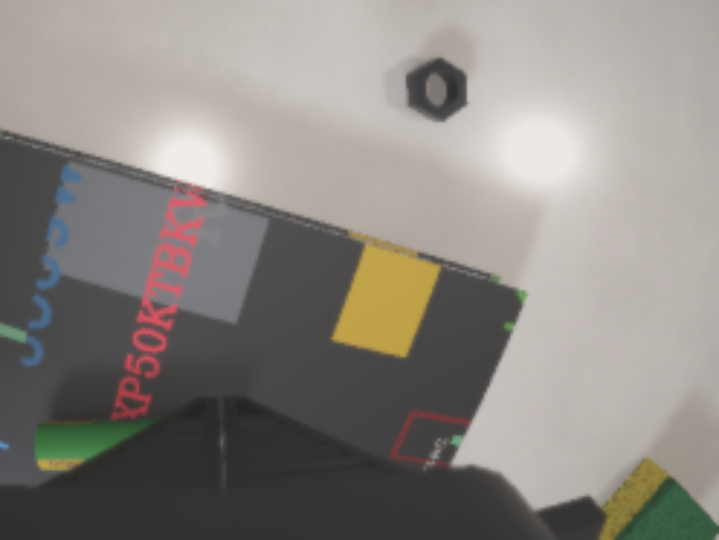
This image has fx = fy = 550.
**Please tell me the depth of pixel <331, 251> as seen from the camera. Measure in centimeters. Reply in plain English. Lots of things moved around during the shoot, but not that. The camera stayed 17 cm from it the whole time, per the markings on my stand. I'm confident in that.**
Relative to the camera, pixel <331, 251> sits at a depth of 17 cm.

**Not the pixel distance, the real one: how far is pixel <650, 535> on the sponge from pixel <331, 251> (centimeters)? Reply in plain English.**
As the crow flies, pixel <650, 535> on the sponge to pixel <331, 251> is 24.4 cm.

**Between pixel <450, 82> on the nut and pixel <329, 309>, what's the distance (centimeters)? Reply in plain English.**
A string stretched from pixel <450, 82> on the nut to pixel <329, 309> would measure 8.7 cm.

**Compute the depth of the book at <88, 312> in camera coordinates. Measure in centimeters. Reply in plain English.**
Measured from the camera, the book at <88, 312> is 15.4 cm away.

